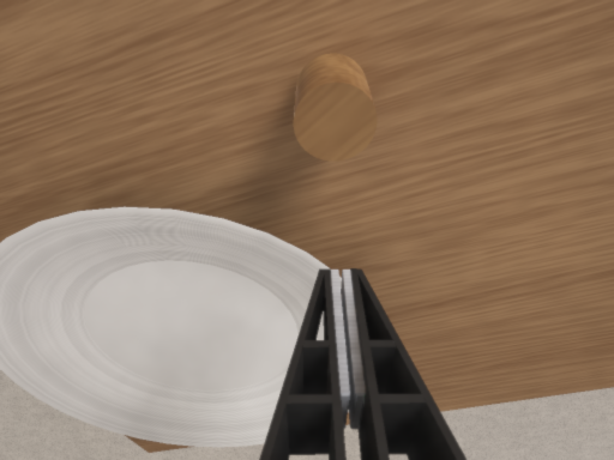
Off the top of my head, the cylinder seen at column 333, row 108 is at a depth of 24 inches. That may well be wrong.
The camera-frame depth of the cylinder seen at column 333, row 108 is 4.7 inches.
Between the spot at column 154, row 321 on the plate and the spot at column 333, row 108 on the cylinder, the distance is 6.5 inches.
